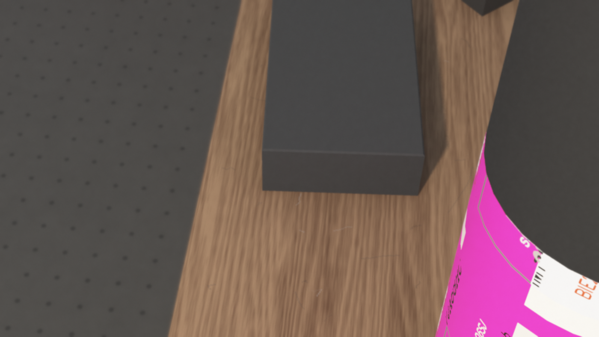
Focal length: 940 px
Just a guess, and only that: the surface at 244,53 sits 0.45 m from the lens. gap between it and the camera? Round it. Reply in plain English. The depth is 0.53 m.
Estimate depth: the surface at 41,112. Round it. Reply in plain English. 1.69 m, roughly.
